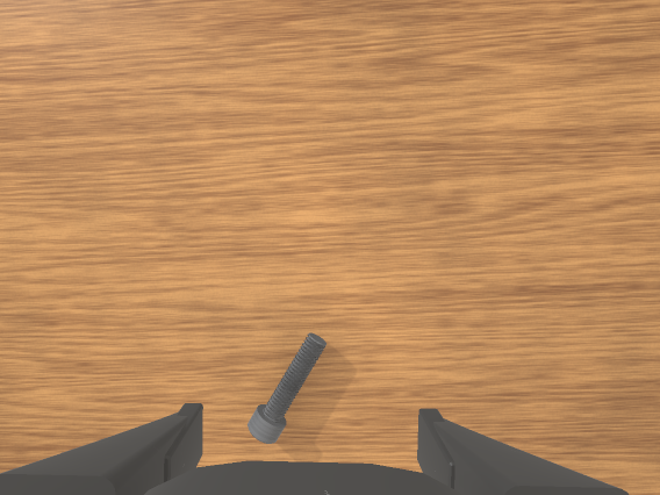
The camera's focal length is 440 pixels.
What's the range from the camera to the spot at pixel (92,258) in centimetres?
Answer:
Approx. 16.2cm
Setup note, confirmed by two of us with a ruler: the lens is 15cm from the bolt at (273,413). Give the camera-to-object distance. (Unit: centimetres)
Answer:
15cm
